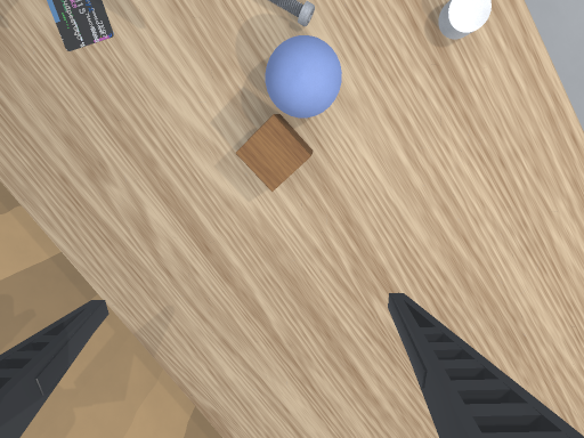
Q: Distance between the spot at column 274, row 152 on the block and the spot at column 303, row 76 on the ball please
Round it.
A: 7 cm.
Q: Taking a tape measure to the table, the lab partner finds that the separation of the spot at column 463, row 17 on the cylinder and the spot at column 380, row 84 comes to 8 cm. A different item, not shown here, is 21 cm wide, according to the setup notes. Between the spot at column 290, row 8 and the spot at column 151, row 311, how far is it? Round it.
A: 37 cm.
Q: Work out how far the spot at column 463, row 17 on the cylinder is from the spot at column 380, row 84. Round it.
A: 8 cm.
